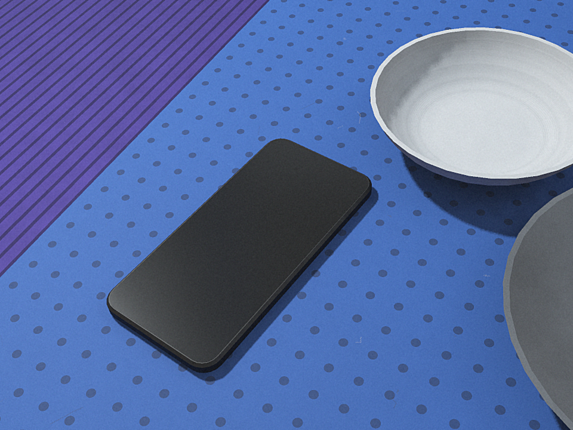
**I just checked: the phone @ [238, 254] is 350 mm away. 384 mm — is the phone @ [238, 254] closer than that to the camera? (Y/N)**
Y

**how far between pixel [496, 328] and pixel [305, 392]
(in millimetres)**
88 mm

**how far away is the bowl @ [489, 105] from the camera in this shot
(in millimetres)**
415 mm

